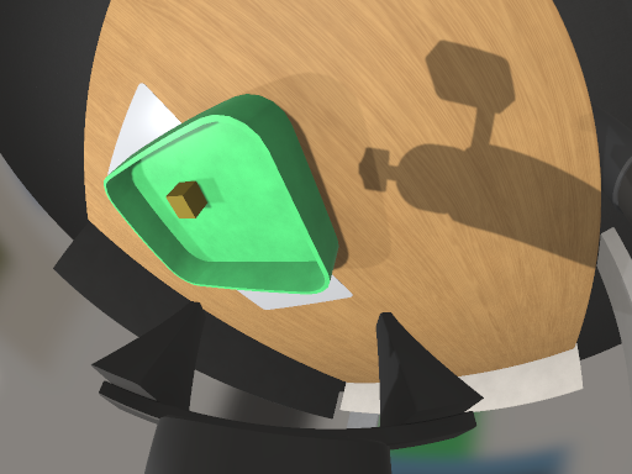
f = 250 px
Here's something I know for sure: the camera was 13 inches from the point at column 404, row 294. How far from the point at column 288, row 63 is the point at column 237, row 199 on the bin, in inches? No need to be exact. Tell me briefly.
I get 6 inches.
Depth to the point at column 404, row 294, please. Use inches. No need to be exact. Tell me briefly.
The depth is 13 inches.
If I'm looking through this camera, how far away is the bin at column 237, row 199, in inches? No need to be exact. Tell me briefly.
11 inches from the camera.
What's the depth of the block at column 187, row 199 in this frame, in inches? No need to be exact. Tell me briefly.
10 inches.
